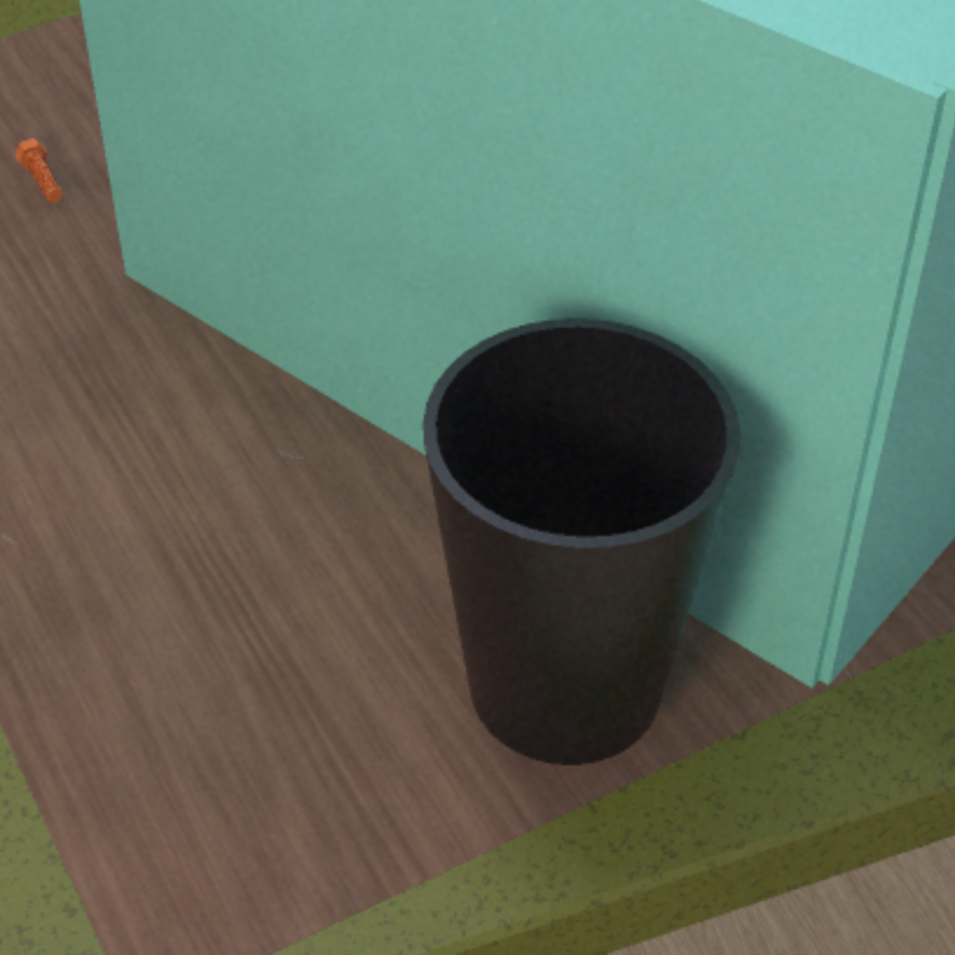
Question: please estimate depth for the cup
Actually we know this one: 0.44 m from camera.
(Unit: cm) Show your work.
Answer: Depth = 44.0 cm (as stated)
There's nothing to calculate: the depth is 44.0 cm.
